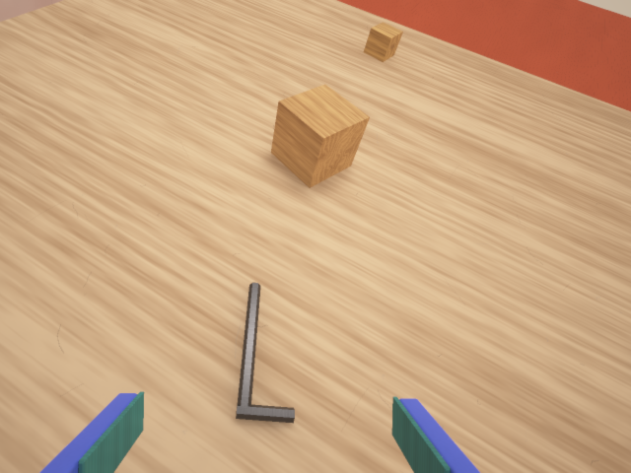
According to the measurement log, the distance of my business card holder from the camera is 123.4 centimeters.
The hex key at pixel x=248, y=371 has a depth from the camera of 19.4 centimeters.
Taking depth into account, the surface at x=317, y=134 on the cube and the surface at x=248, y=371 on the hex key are 16.1 centimeters apart.
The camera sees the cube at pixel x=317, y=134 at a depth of 25.9 centimeters.
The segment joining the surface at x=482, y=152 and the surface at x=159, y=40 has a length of 35.2 centimeters.
